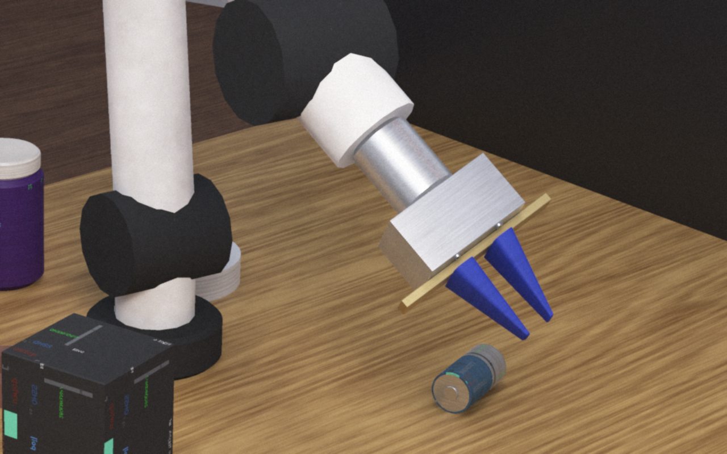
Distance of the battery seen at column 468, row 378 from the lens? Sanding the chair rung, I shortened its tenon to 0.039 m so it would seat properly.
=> approximately 1.78 m
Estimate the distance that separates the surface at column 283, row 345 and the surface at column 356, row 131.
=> approximately 0.45 m
